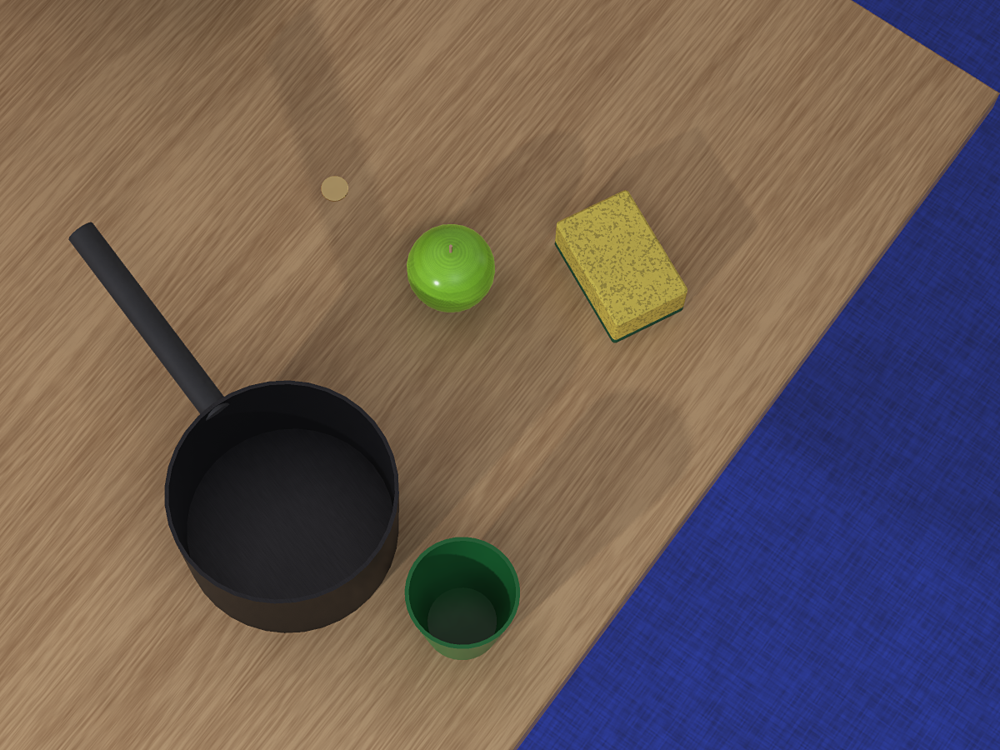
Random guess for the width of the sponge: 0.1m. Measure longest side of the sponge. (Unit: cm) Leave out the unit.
11

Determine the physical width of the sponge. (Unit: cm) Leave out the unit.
7

